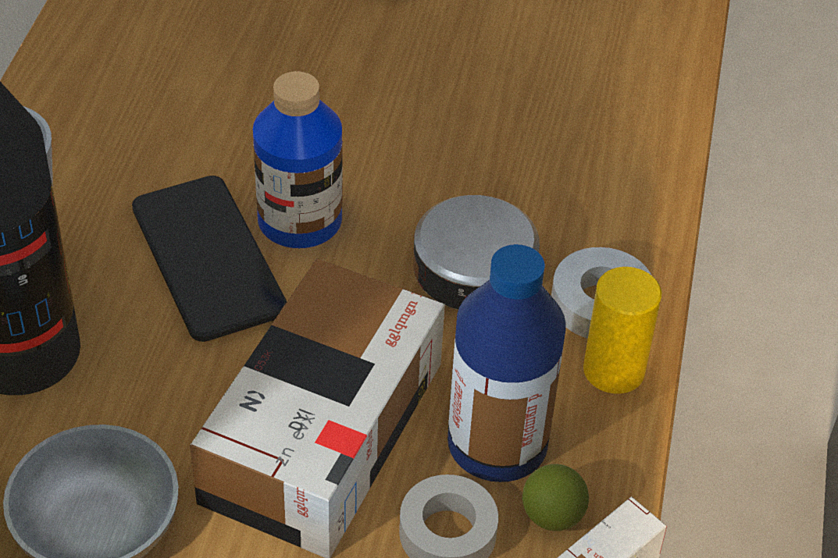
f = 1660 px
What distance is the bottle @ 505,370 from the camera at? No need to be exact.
about 95 cm
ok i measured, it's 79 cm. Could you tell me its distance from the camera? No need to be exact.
79 cm
